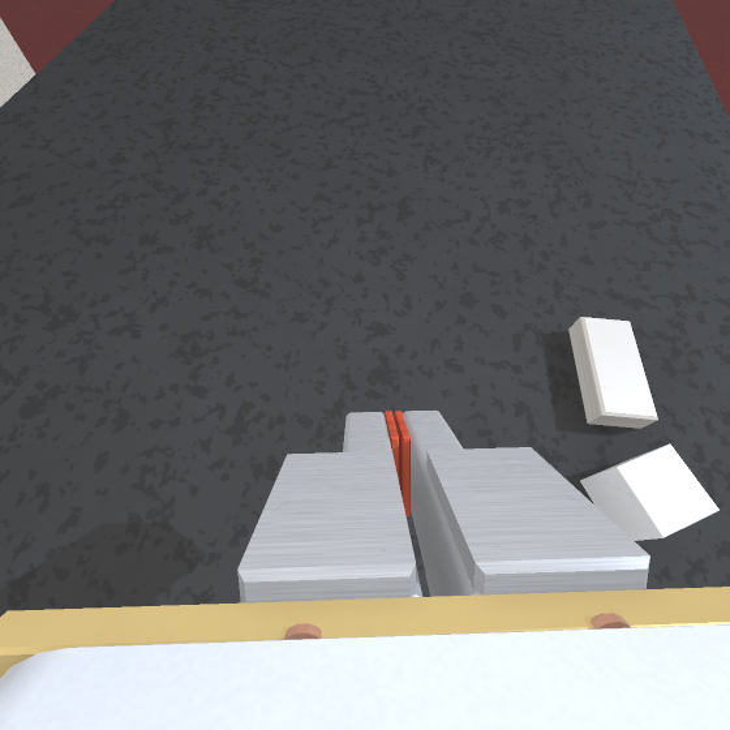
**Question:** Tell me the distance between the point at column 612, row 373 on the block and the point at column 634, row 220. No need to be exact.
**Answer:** Somewhere around 15 cm.

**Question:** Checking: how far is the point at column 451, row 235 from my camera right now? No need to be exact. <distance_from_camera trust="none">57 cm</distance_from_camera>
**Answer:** 27 cm from the camera.

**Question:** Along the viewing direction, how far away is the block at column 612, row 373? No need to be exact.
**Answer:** About 21 cm.

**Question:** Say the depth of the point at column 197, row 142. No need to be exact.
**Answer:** That's 31 cm.

